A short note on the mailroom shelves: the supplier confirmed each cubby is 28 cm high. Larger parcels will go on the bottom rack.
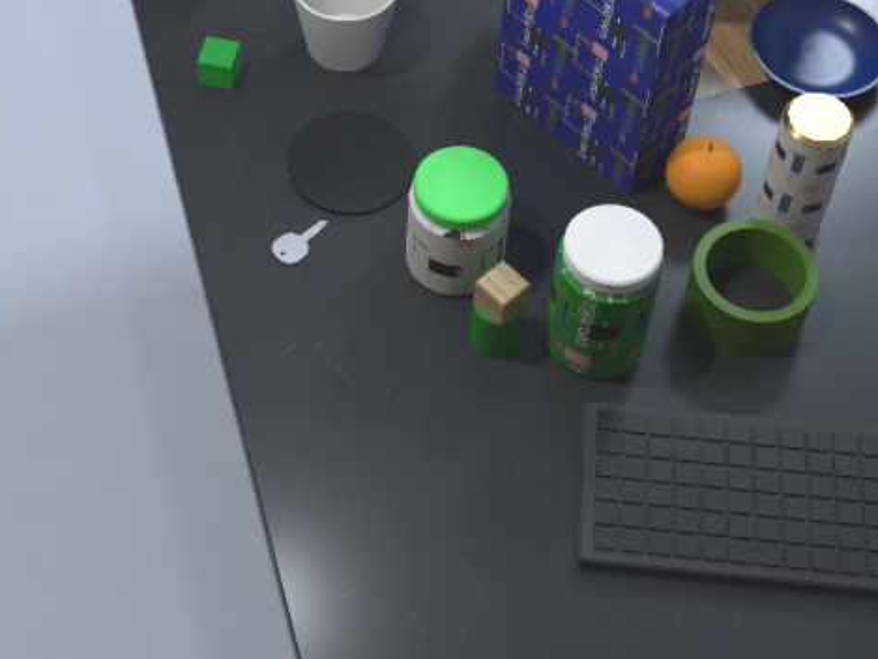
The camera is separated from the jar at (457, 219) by 143 cm.
